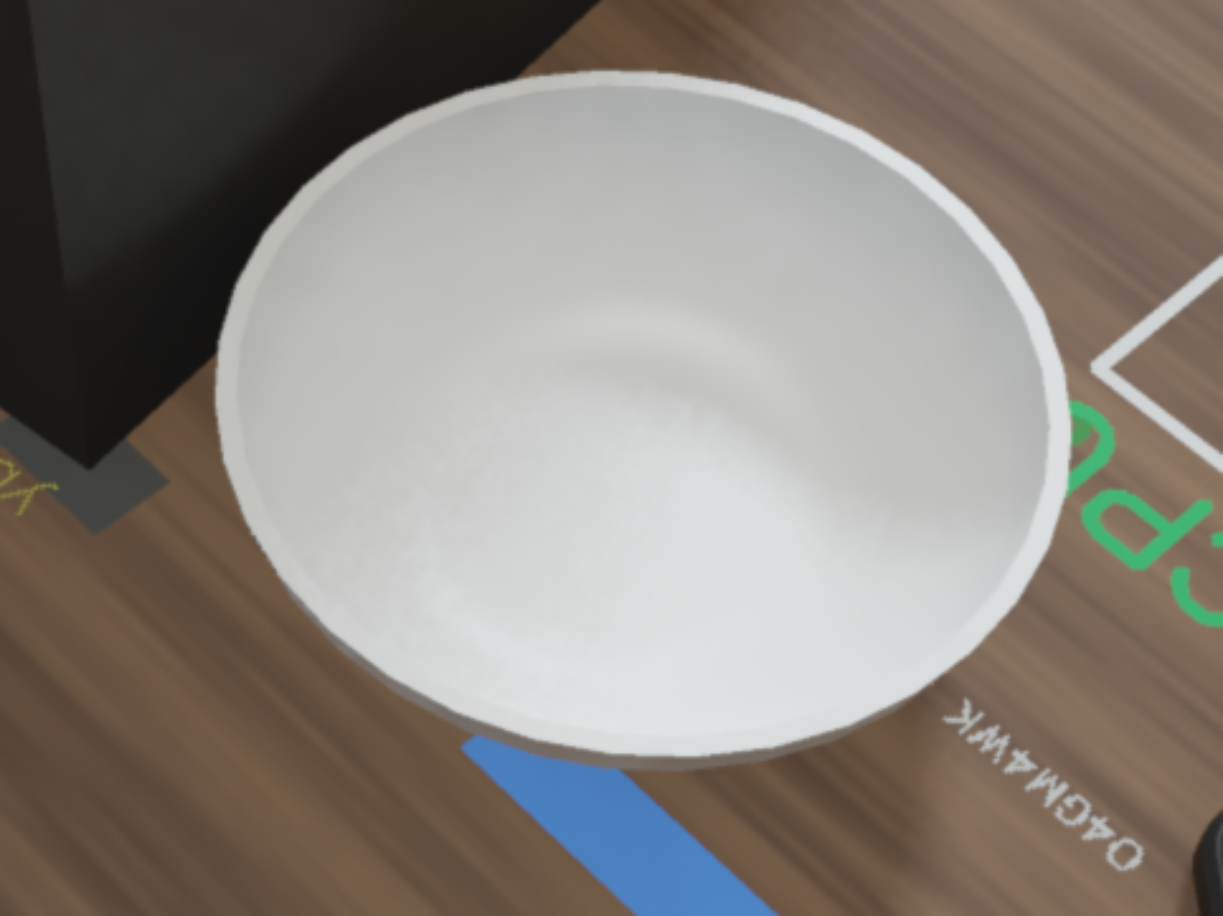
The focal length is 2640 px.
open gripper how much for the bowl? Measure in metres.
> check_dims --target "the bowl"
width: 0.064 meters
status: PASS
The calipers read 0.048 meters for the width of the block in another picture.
0.064 meters wide.
